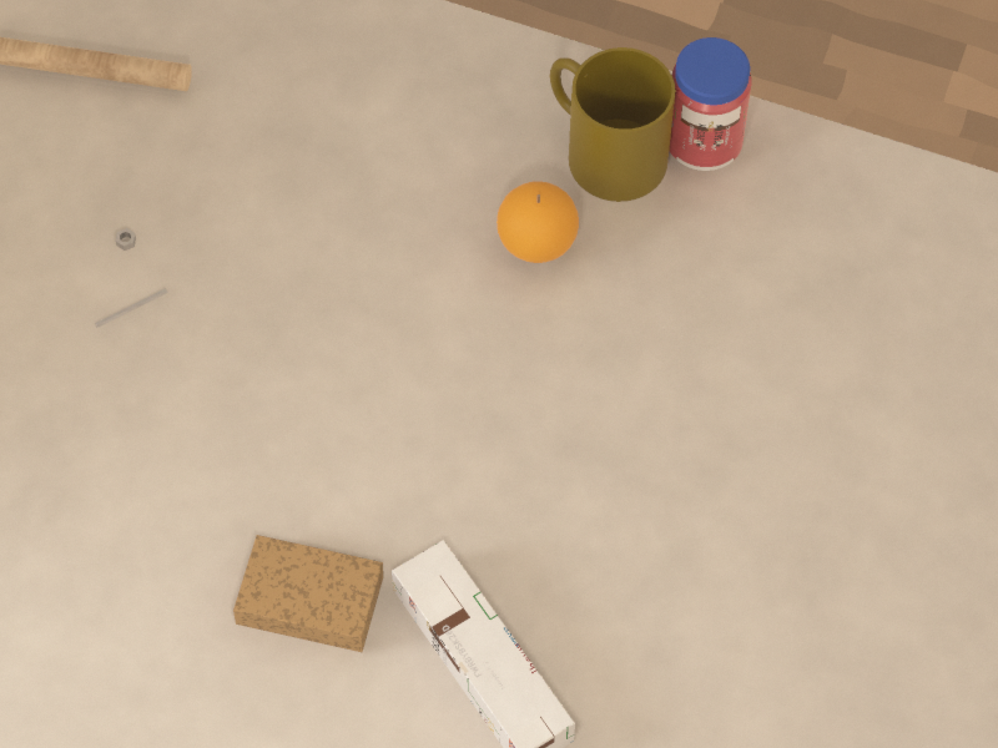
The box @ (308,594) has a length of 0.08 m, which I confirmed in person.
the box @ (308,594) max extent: 0.08 m
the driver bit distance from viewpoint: 1.76 m
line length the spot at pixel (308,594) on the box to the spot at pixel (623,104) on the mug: 0.4 m
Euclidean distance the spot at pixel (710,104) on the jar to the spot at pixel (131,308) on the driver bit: 0.39 m
